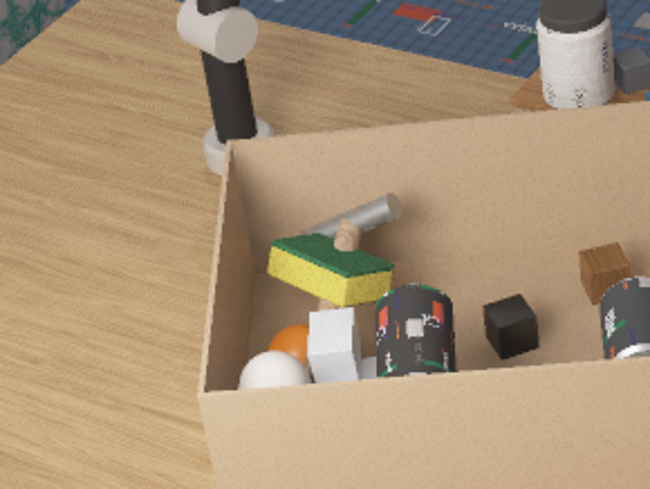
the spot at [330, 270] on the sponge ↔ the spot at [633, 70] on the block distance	0.42 meters
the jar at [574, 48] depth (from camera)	2.38 meters
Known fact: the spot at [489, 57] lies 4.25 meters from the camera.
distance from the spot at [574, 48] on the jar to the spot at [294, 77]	0.47 meters
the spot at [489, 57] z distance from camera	4.25 meters
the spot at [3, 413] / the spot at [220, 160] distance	0.43 meters
